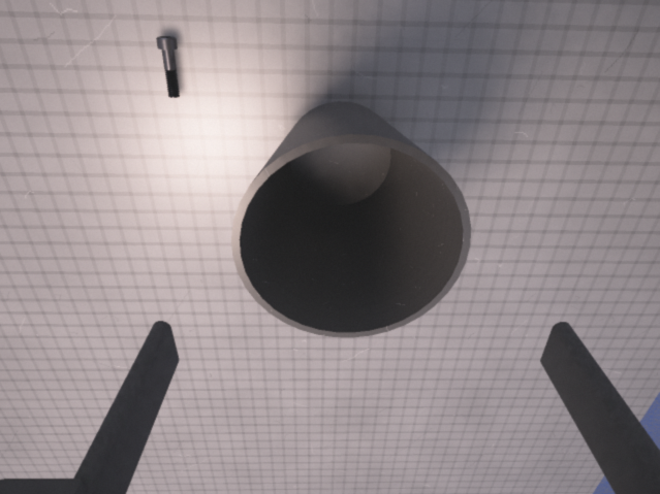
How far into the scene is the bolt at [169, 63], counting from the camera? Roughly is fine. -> 21 cm
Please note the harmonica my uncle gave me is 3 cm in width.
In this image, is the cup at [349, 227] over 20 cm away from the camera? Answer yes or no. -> Yes
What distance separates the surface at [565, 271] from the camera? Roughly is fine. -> 29 cm
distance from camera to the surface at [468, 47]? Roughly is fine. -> 22 cm
